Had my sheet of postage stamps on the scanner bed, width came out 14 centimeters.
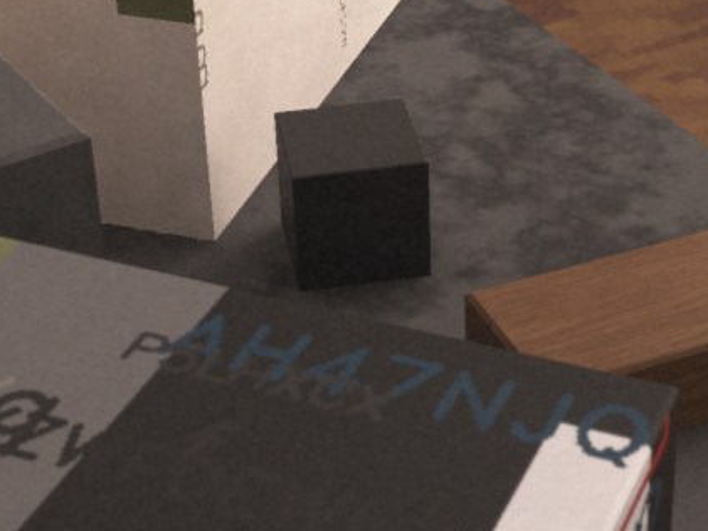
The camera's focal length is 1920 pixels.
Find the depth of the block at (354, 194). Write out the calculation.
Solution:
Real size ~ 3.0 cm
Endpoints: (281, 203), (428, 186)
Apparent size = sqrt((428 - 281)**2 + (203 - 186)**2) = 148 px
Distance = focal length * real size / apparent size = 1920 * 3.0 / 148 = 38.9 cm
